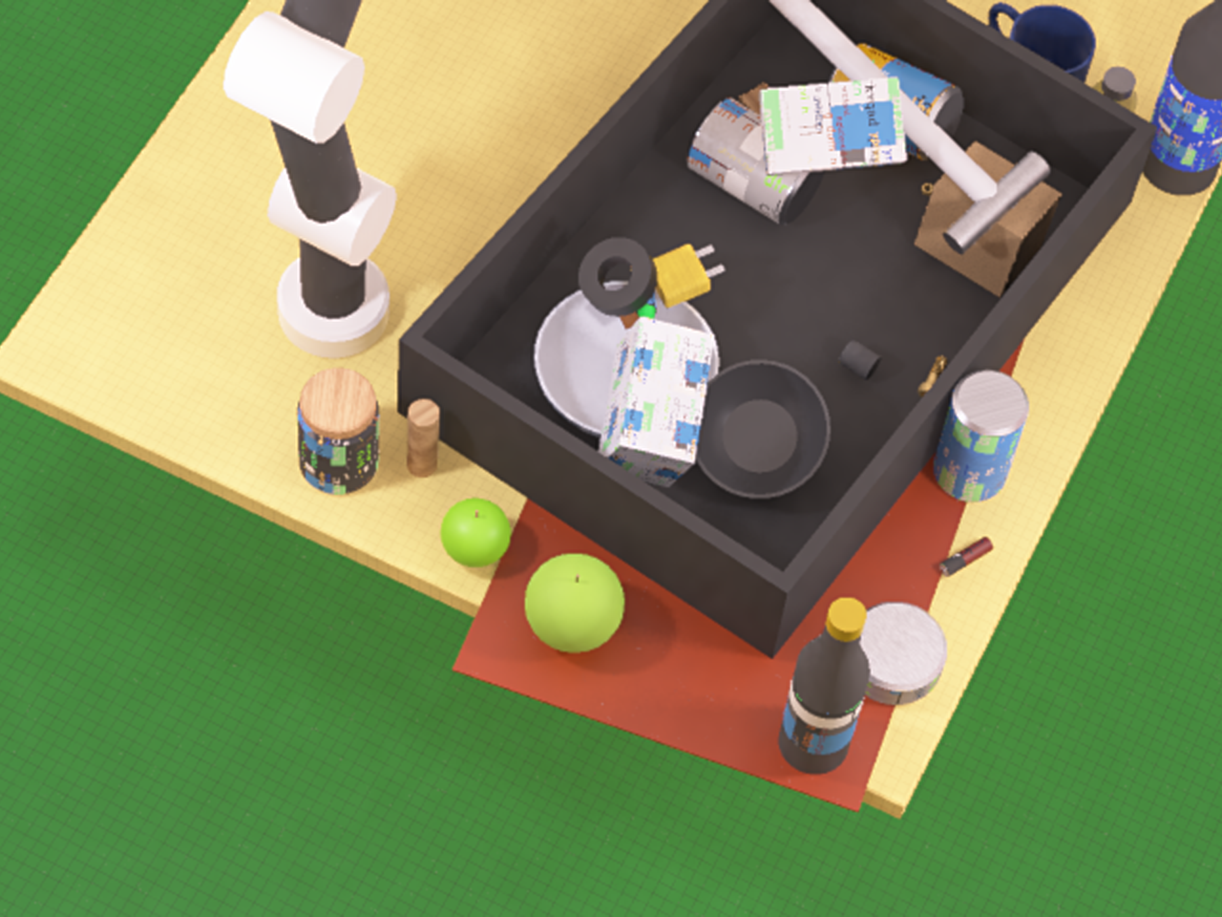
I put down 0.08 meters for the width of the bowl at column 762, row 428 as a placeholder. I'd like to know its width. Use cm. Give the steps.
Distance ~ 294.3 cm
Opposite edges: (701, 419), (827, 439)
Size in pixels = sqrt((827 - 701)**2 + (439 - 419)**2) = 128 px
Focal length ~ 3380 px
True size = distance * size in pixels / focal length = 294.3 * 128 / 3380 = 11.1 cm
